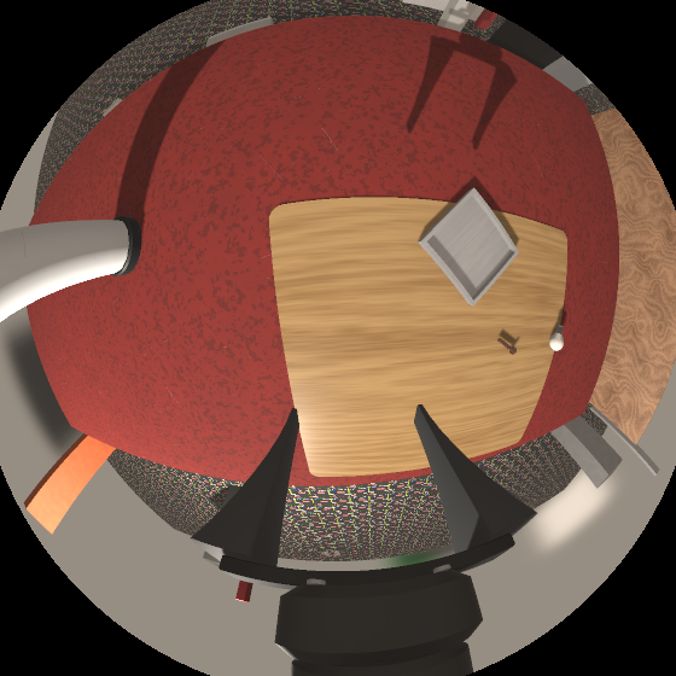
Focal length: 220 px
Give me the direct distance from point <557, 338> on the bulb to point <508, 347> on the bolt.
10.6 cm
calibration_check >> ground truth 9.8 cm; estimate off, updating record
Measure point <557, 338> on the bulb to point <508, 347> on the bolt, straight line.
9.8 cm
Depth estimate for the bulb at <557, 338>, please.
21.1 cm
